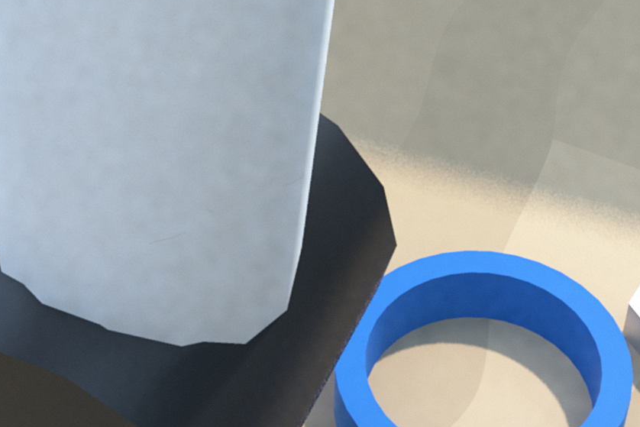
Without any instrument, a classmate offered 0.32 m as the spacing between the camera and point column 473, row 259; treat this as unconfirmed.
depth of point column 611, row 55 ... 0.689 m.
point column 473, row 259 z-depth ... 0.584 m.
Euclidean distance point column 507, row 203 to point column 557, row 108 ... 0.056 m.
